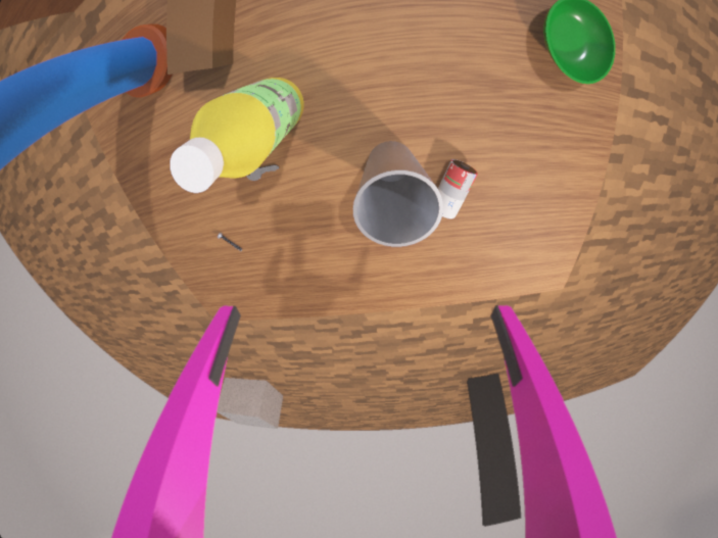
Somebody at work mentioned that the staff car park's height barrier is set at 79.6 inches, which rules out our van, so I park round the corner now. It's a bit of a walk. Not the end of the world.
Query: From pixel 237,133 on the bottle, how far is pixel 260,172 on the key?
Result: 6.5 inches
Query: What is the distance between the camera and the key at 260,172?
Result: 12 inches
